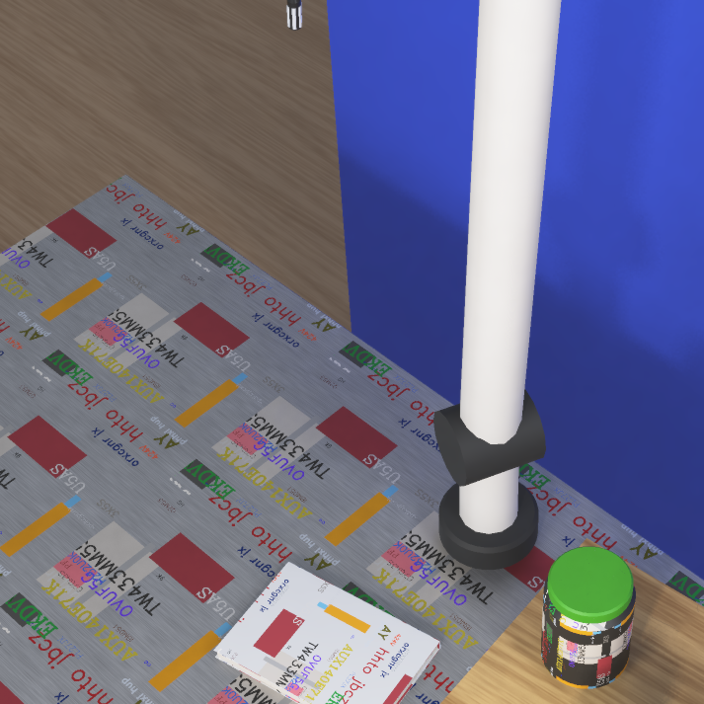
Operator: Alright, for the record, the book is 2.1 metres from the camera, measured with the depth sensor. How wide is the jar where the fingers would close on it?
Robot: approximately 0.1 metres
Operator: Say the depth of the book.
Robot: 2.1 metres
